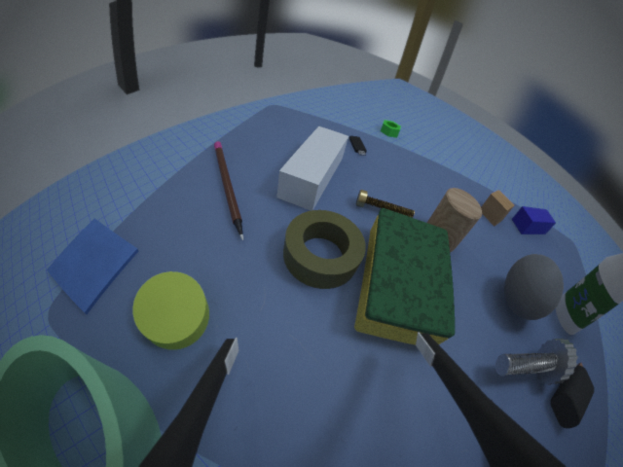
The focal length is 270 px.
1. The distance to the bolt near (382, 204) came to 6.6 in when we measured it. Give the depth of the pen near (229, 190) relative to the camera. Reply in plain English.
It's 6.1 in away.
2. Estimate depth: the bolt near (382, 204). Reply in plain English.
Depth: 6.6 in.
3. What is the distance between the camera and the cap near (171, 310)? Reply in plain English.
The depth is 3.9 in.
